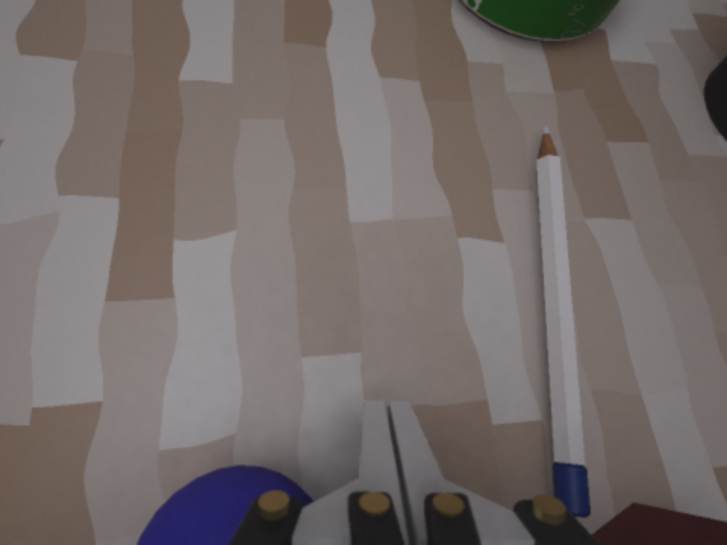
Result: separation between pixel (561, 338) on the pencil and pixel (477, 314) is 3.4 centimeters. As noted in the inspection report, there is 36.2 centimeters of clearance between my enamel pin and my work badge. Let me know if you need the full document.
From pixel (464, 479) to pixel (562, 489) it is 3.5 centimeters.
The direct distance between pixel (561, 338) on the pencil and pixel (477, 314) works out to 3.4 centimeters.
